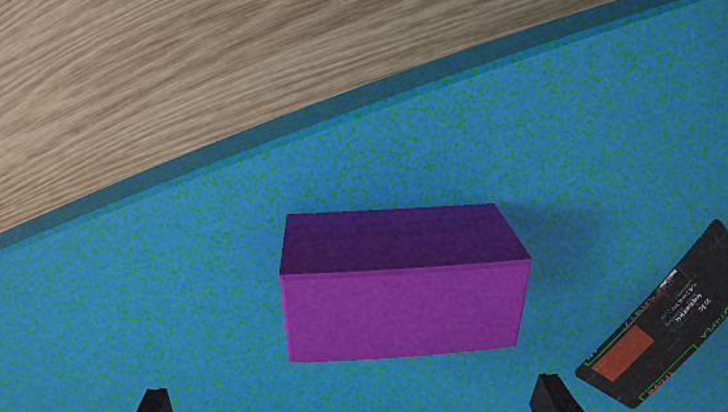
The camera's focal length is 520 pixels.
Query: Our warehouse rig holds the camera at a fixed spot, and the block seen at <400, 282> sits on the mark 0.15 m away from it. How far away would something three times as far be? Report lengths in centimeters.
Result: 45 centimeters
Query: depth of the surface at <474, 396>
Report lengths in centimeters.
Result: 23.3 centimeters
